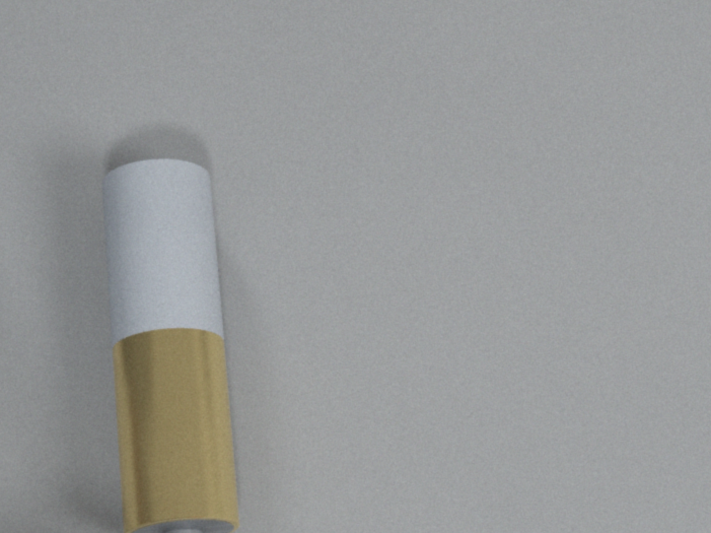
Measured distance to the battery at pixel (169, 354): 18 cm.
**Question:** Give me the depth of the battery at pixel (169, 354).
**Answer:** 18 cm.

